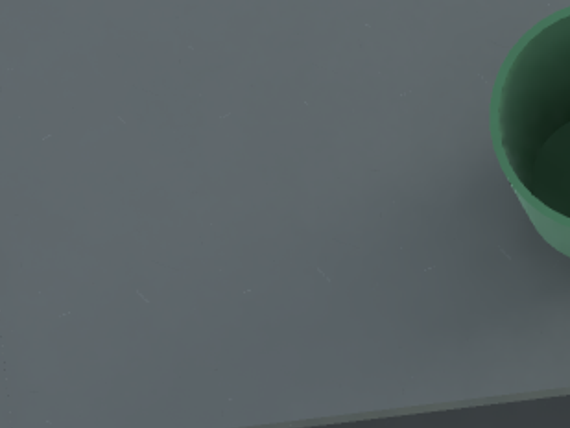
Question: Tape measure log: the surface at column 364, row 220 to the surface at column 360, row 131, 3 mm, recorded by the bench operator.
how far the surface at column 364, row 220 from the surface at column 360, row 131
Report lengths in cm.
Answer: Roughly 3 centimeters. The 3 mm figure must have the wrong number or unit.

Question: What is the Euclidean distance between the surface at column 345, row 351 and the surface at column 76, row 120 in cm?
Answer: 13 centimeters

